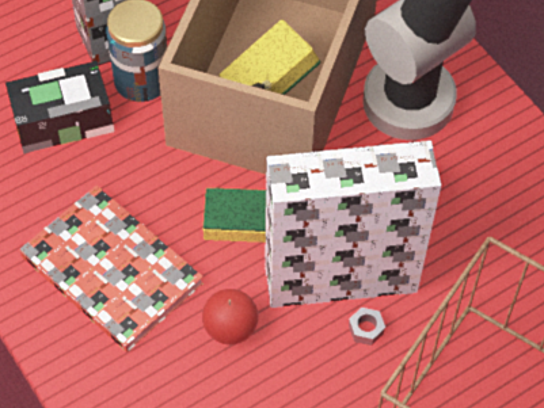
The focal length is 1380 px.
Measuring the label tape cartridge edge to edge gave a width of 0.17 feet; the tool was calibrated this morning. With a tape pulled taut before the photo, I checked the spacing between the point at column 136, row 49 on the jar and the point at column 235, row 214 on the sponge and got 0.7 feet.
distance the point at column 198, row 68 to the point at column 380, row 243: 1.1 feet
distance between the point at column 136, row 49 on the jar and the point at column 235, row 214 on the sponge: 0.7 feet
